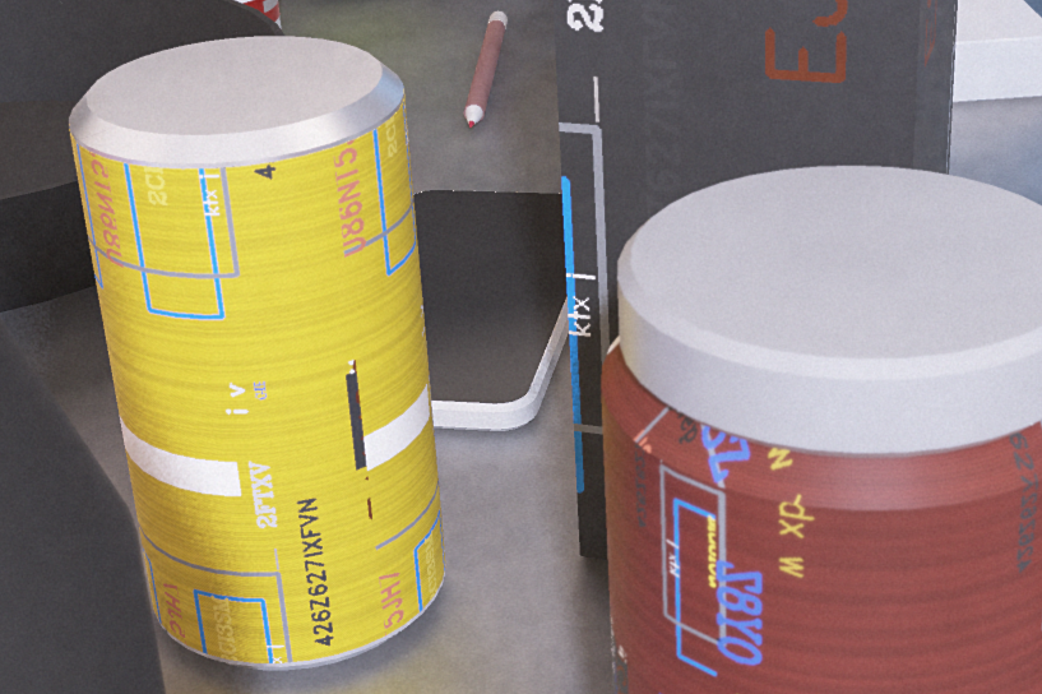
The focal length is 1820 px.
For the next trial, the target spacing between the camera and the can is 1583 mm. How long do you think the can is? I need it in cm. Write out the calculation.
Distance ≈ 38.2 cm
Edges: (227, 38), (306, 668)
Span in pixels = √((306 − 227)² + (668 − 38)²) = 635 px
True span = distance × span in pixels ÷ focal length = 38.2 × 635 ÷ 1820 = 13.3 cm
